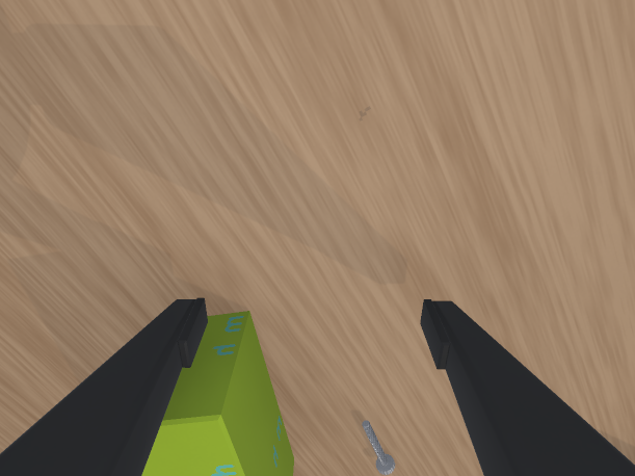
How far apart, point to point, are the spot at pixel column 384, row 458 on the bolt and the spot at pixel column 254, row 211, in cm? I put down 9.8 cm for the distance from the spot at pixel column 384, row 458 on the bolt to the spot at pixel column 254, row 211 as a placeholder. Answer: ~10.7 cm
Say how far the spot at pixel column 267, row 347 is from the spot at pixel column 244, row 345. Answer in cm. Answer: ~1.9 cm
